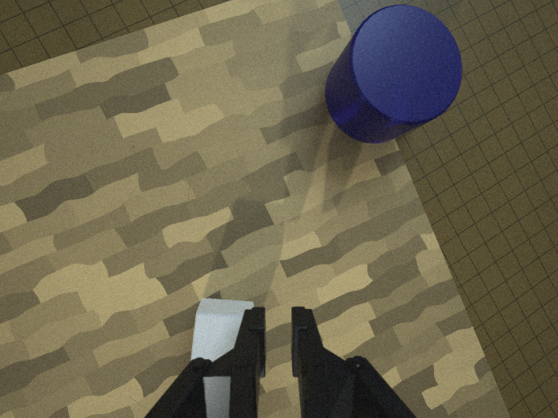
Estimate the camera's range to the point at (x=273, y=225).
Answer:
Approximately 7.4 in.
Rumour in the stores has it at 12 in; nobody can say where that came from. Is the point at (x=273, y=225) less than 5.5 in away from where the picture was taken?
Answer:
Nope.
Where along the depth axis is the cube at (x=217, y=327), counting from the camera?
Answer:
Estimated at 6 in.
